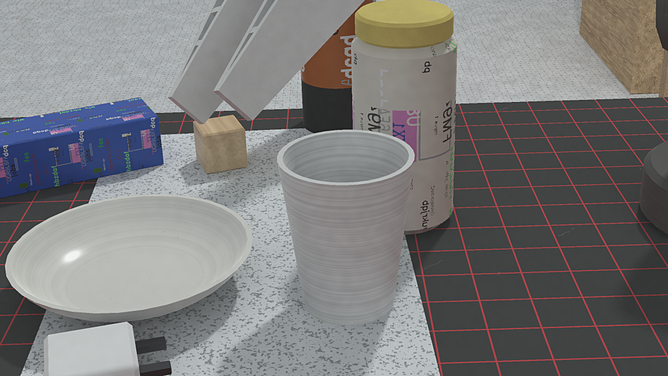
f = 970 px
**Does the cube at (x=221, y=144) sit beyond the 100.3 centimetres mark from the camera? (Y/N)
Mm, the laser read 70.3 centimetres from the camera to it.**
N.

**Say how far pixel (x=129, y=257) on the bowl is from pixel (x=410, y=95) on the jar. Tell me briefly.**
It comes to 19.6 centimetres.

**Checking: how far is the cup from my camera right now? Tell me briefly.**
49 centimetres.

